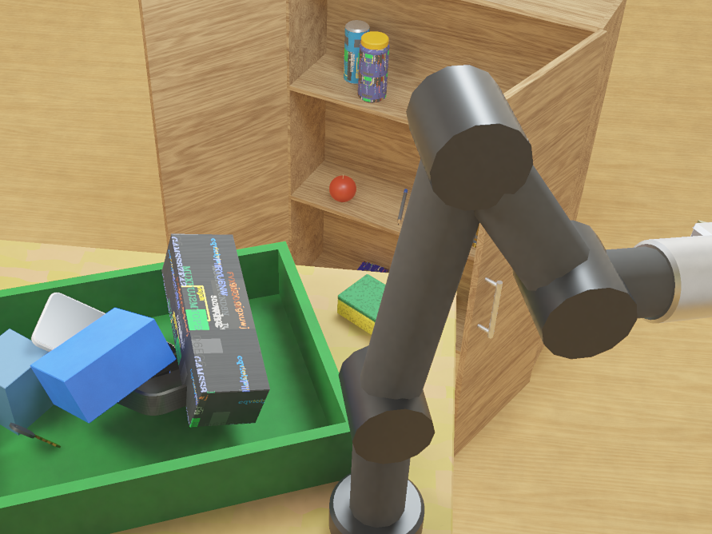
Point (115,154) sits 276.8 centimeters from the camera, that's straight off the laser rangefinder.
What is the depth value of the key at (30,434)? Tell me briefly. It's 89.9 centimeters away.
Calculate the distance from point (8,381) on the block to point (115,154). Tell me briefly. I get 195.5 centimeters.
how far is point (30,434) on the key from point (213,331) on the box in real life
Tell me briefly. 19.6 centimeters
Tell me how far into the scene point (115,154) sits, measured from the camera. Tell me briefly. Based on your figure, 276.8 centimeters.
